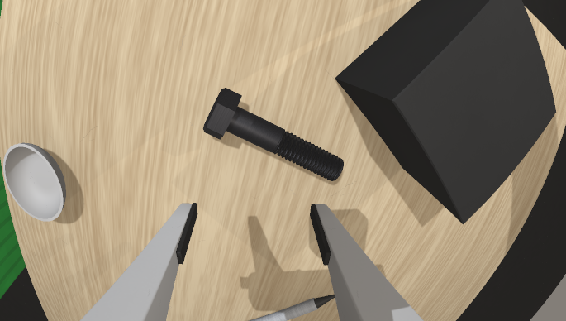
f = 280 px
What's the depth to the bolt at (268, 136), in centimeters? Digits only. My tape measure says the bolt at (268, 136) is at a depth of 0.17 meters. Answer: 17
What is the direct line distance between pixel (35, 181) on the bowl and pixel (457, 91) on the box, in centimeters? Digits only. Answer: 31.3
